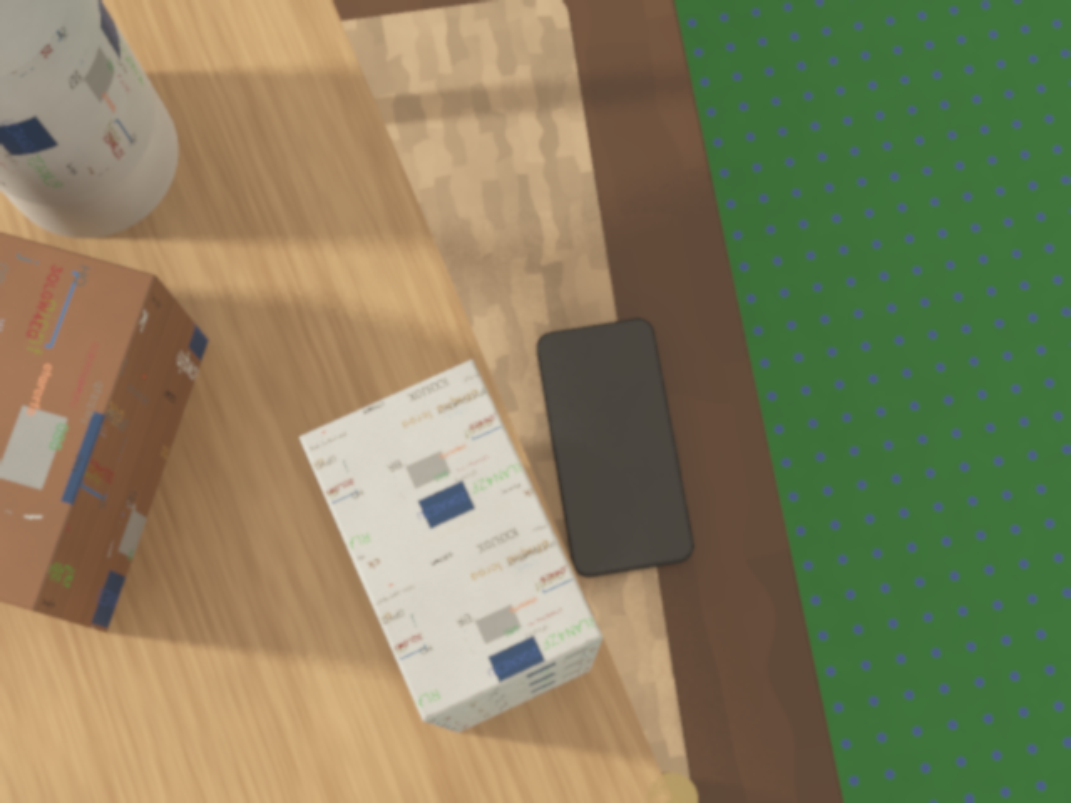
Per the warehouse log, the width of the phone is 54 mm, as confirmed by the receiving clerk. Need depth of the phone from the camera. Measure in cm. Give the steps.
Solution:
True size ≈ 5.4 cm (as stated)
Opposite edges: (555, 457), (674, 437)
Apparent size = √((674 - 555)² + (457 - 437)²) = 121 px
Focal length ≈ 1540 px
Depth = focal length · true size / apparent size = 1540 · 5.4 / 121 = 68.7 cm
